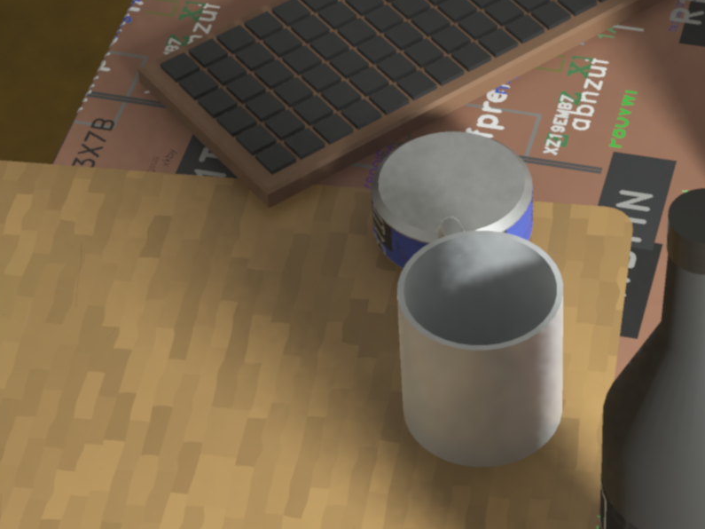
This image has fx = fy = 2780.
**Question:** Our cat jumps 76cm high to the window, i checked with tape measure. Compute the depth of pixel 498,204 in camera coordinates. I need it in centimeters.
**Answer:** 144cm

